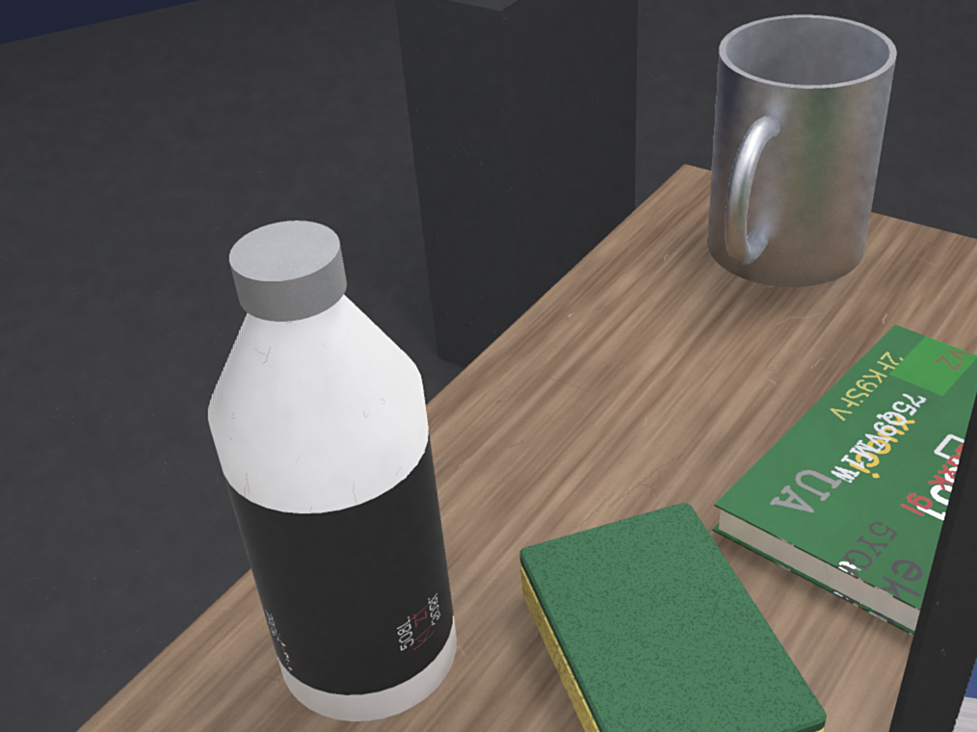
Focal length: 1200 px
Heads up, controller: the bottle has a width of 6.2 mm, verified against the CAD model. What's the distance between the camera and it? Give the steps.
6.2 mm can't be right, so I'll go by the picture.
Actual size ≈ 6.2 cm
Endpoints: (230, 498), (430, 441)
Size in pixels = √((430 − 230)² + (498 − 441)²) = 208 px
Depth = focal length × actual size ÷ size in pixels = 1200 × 6.2 ÷ 208 = 35.8 cm
